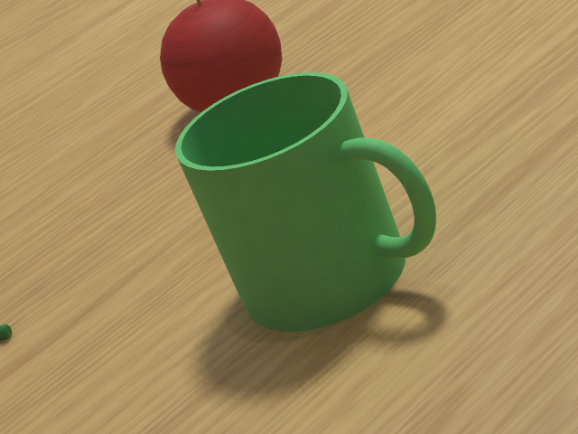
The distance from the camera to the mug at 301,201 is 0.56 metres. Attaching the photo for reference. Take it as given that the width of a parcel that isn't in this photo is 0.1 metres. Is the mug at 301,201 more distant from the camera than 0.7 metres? no
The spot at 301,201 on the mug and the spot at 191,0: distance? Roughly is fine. 0.54 metres
